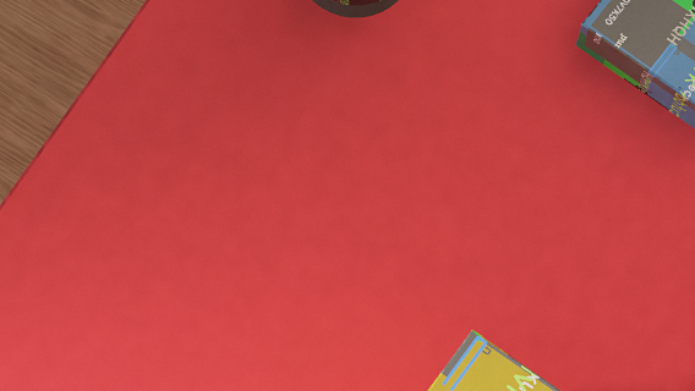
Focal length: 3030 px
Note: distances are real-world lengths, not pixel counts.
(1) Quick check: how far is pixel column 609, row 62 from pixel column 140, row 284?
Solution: 0.2m
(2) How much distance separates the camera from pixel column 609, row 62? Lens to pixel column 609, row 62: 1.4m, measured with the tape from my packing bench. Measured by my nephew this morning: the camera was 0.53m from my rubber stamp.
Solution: 1.4m
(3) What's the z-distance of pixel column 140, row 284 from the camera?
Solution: 1.4m
